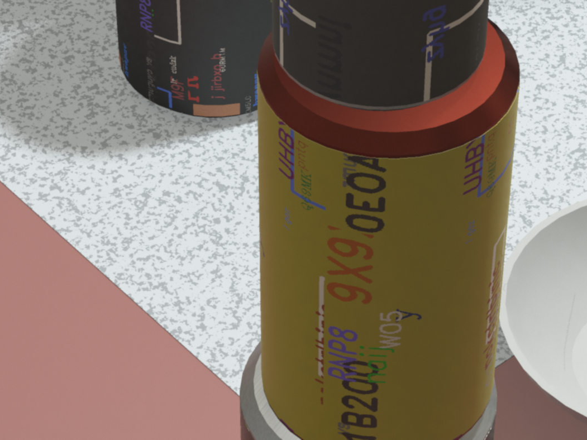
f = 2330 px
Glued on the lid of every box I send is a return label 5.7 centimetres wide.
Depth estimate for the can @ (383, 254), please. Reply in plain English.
Its depth is about 58.5 centimetres.
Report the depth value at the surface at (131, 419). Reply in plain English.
85 centimetres from the camera.
